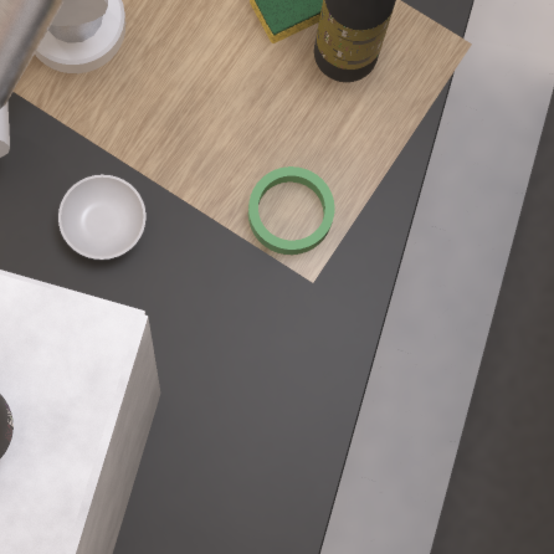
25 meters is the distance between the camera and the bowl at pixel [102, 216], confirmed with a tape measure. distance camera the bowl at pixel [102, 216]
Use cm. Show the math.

25 meters can't be right, so I'll go by the picture.
True size ≈ 9.7 cm
Edges: (59, 217), (144, 217)
Size in pixels = 144 − 59 = 85 px
Focal length ≈ 1440 px
Depth = focal length × true size ÷ size in pixels = 1440 × 9.7 ÷ 85 = 164.3 cm
